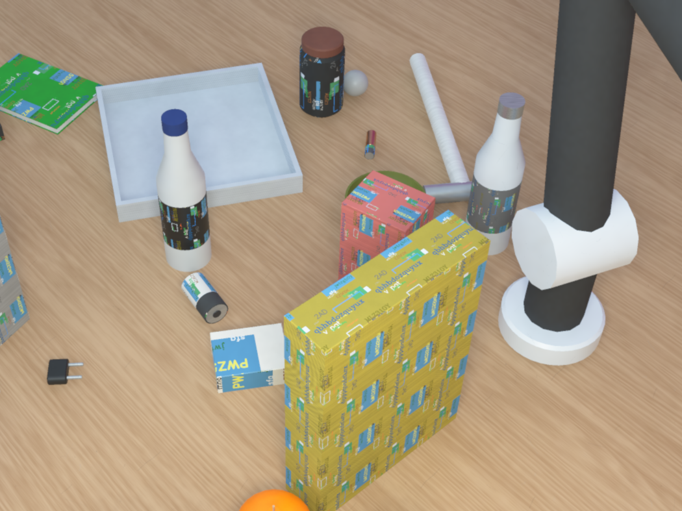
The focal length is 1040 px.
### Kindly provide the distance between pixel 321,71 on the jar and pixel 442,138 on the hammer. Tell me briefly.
Around 19.8 centimetres, point to point.

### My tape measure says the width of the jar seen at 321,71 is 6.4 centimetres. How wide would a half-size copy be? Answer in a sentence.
That comes to 3.2 centimetres.

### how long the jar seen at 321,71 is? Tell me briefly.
13.3 centimetres end to end.

